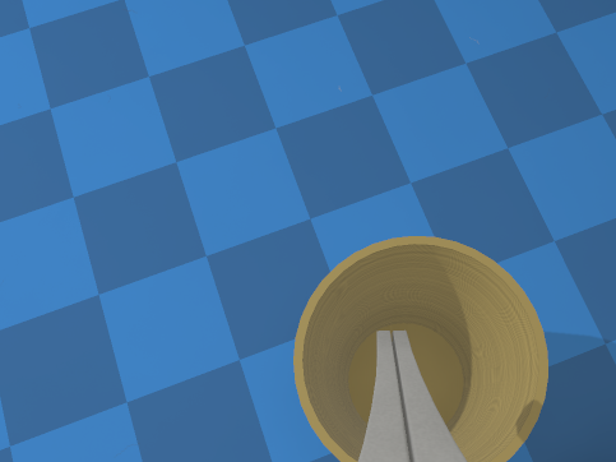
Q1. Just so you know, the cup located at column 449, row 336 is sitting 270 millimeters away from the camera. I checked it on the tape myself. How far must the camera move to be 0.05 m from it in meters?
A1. 0.22 m

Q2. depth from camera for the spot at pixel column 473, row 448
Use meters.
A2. ~0.206 m

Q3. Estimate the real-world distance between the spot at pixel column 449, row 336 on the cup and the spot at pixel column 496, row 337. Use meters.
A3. ~0.045 m

